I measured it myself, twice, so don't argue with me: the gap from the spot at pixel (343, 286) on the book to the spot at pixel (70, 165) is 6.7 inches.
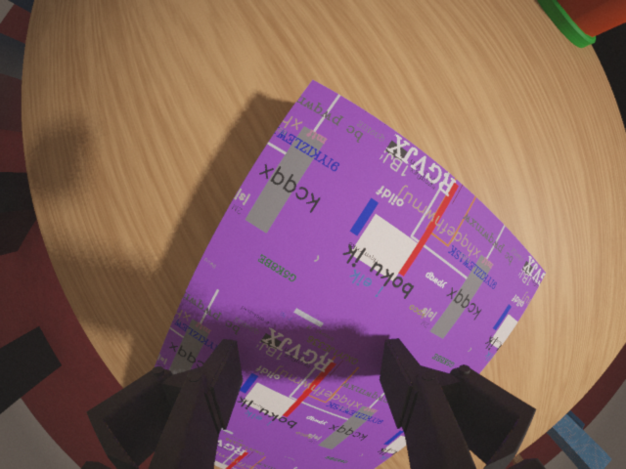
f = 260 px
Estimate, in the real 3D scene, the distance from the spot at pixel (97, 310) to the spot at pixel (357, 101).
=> 7.4 inches.
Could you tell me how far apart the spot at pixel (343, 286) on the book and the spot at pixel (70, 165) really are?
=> 6.7 inches.
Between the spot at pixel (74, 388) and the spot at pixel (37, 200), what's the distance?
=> 74.3 inches.
